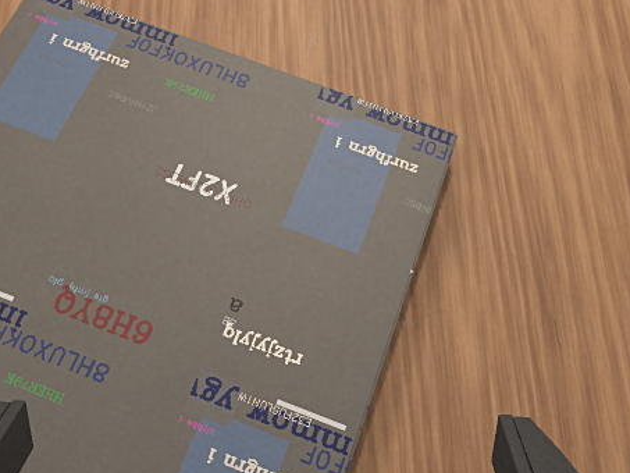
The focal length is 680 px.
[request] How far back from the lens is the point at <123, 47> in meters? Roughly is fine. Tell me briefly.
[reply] Depth: 0.23 m.
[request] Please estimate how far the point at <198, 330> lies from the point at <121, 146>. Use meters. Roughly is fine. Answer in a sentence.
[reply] I get 0.06 m.
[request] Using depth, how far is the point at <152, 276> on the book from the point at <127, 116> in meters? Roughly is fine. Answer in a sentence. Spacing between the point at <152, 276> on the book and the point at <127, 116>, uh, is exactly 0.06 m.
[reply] I get 0.06 m.
